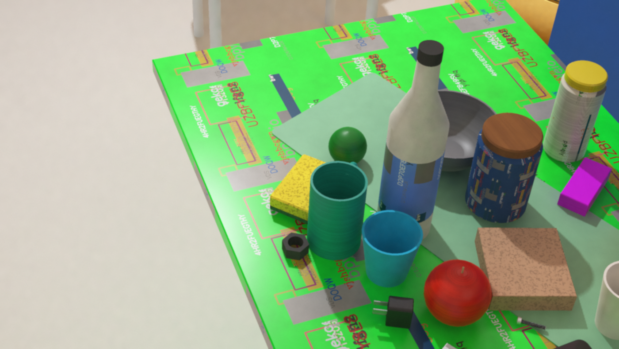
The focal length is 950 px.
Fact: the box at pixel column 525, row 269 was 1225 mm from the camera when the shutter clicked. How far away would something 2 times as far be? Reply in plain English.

Going by the figure you gave, it's 2450 mm.

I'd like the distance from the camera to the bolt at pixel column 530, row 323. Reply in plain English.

1190 mm.

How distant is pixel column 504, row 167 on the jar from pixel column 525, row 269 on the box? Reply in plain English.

135 mm

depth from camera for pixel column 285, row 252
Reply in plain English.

1257 mm from the camera.

